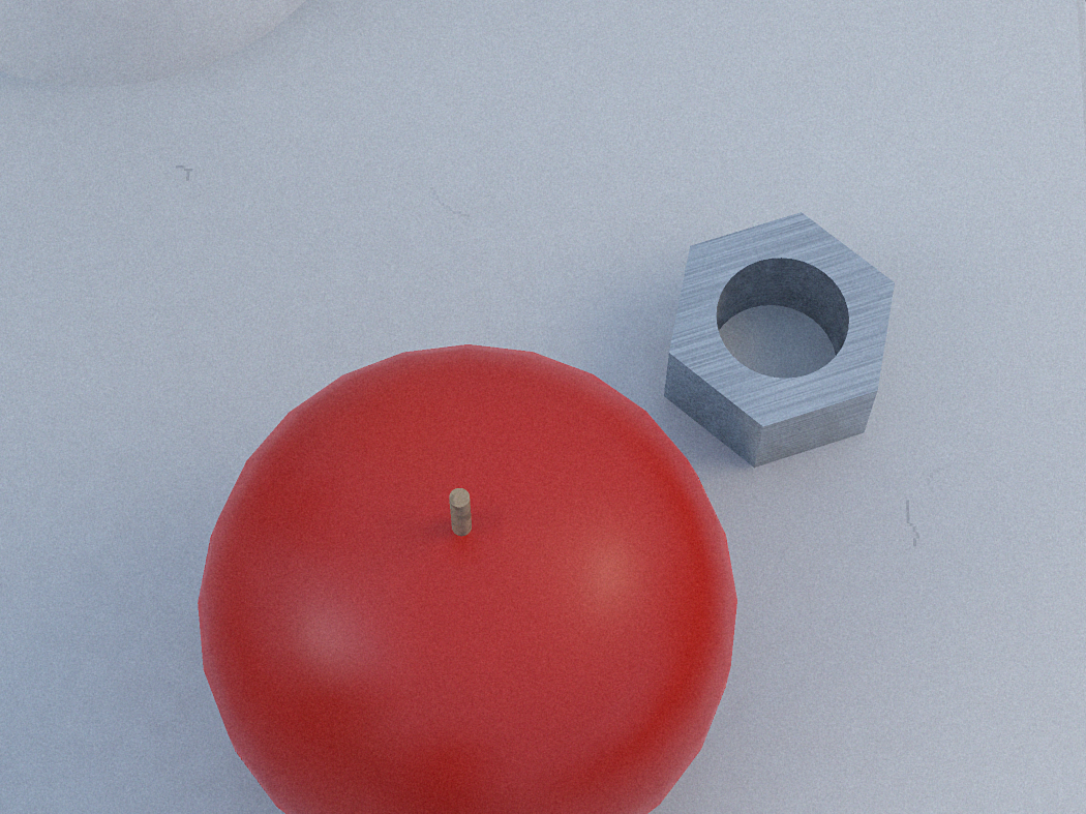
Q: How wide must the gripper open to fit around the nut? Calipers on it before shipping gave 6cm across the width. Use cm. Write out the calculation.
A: Real size ≈ 6.0 cm (as stated)
Answer: 6.0 cm
